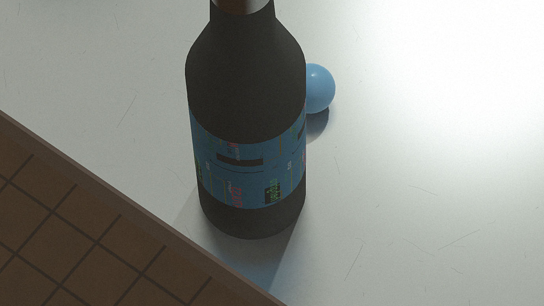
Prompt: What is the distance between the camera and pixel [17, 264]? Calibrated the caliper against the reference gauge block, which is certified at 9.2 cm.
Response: 193.4 cm

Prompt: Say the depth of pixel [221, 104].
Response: 92.2 cm

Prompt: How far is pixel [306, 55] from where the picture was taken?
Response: 110.2 cm

